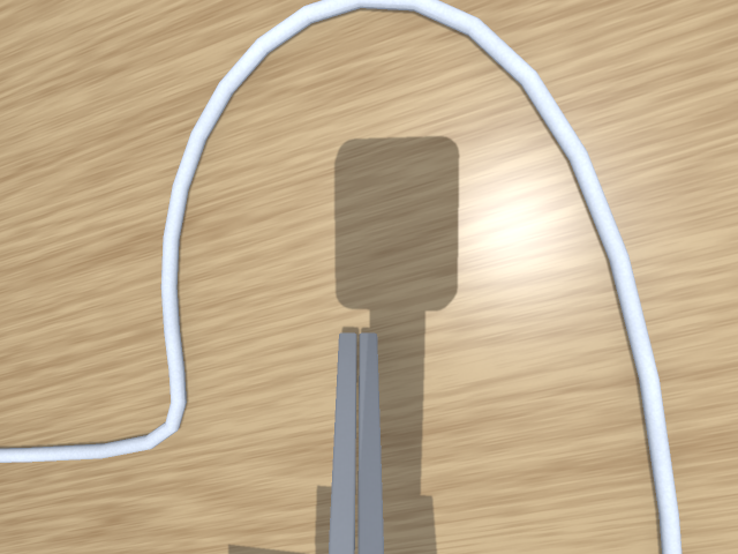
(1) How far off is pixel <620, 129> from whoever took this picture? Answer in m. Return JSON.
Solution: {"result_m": 0.126}
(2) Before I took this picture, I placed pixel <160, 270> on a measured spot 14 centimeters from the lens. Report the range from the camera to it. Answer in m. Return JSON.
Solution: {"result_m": 0.14}
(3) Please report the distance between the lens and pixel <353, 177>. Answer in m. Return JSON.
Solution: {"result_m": 0.128}
